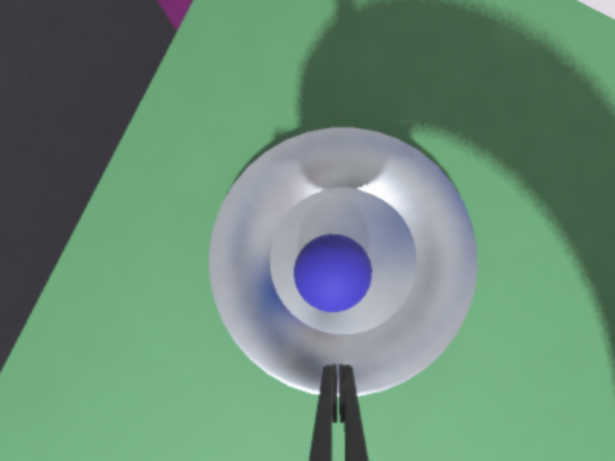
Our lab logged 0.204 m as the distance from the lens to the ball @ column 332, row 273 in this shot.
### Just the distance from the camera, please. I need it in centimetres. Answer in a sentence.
The camera is 20.4 cm from the ball @ column 332, row 273.

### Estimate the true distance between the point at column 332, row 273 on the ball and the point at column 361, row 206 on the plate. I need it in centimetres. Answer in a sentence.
It comes to 7.9 cm.

